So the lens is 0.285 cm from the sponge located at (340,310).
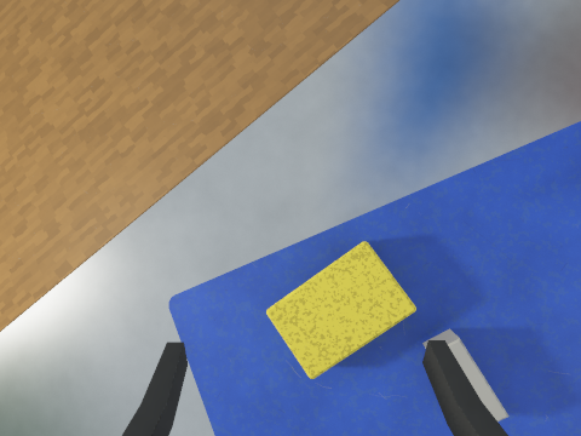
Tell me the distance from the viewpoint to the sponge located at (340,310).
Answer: About 0.285 m, going by the photo. Is 0.285 cm a typo?
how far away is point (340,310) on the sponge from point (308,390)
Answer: 0.084 m
